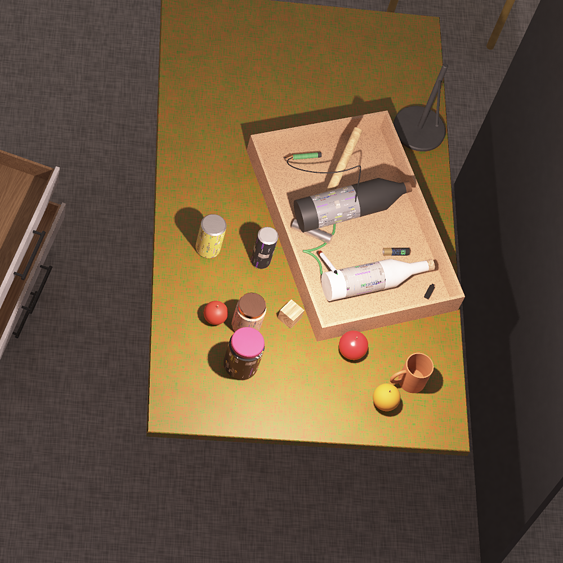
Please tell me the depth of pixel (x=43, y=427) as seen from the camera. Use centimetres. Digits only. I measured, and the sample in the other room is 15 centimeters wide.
504
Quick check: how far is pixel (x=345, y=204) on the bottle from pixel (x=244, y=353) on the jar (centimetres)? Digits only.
53
